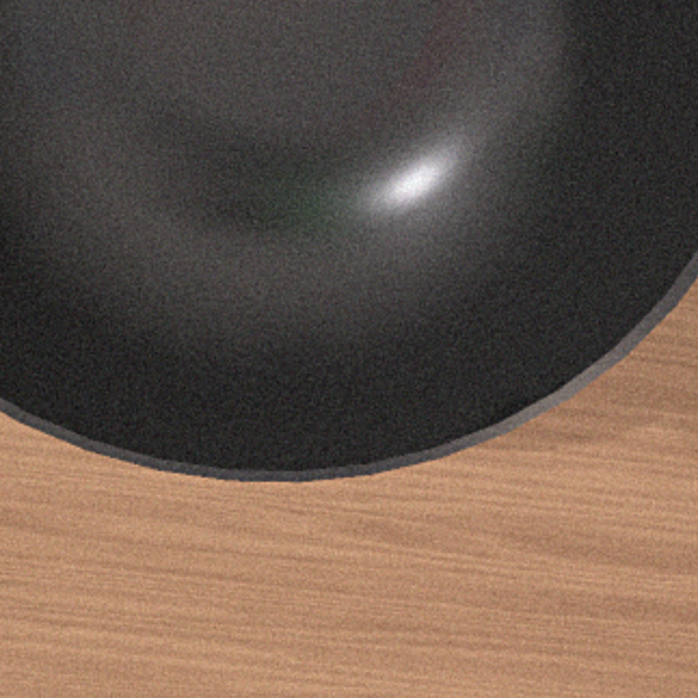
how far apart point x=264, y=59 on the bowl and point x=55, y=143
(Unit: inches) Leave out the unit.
1.7
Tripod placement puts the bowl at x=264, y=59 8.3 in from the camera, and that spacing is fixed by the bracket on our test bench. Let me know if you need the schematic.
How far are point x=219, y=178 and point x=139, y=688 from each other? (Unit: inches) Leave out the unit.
7.1
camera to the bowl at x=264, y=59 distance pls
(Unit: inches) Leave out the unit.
8.3
